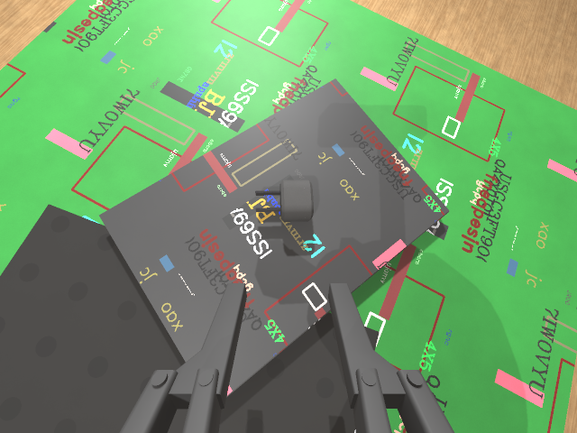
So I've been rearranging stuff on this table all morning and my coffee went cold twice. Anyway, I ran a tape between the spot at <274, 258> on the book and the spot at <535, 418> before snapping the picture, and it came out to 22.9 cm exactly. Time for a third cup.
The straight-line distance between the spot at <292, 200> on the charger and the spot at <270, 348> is 10.2 cm.
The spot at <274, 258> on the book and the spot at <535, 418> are 22.9 cm apart.
